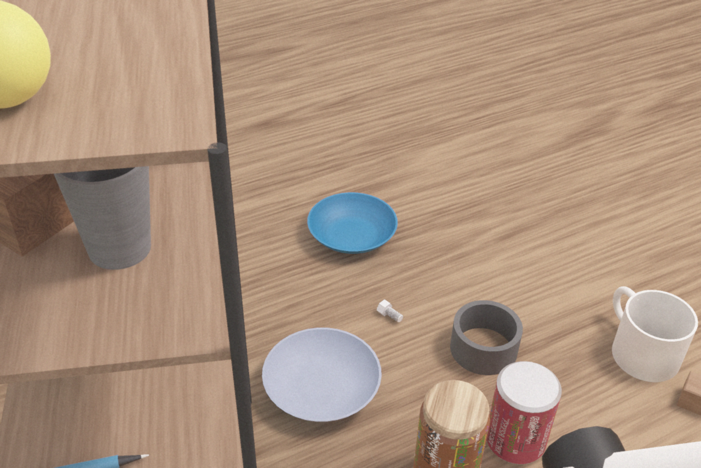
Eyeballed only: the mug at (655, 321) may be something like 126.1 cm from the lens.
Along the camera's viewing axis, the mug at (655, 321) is 116.9 cm out.
